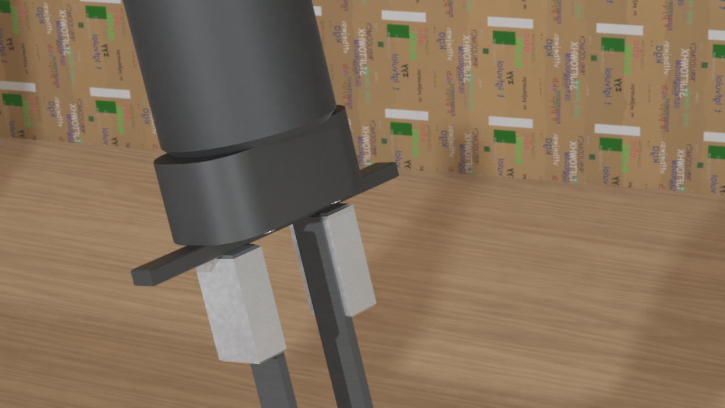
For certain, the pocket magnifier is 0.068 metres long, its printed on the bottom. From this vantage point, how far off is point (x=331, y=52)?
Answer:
Around 3.094 metres.
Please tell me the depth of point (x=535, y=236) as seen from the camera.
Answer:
It's roughly 2.937 metres from the lens.
